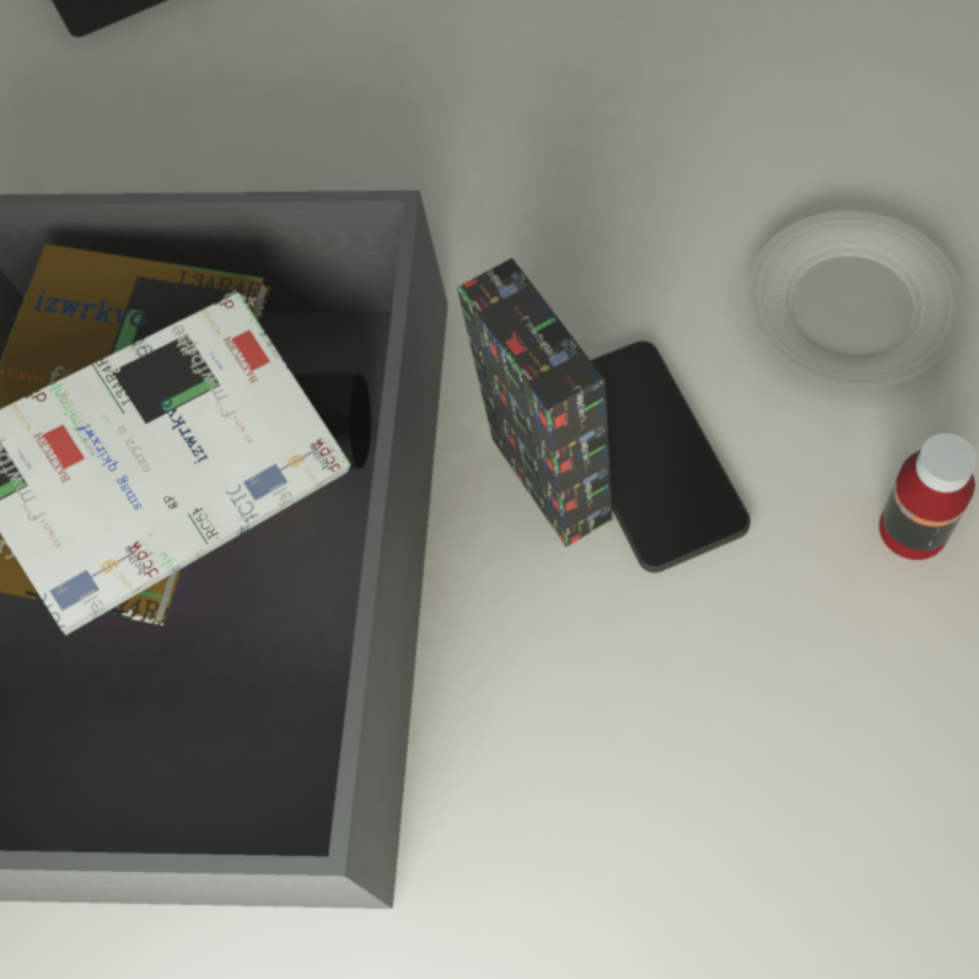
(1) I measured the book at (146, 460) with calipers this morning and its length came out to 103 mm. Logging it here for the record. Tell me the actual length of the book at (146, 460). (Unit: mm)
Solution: Based on your figure, 103 mm.
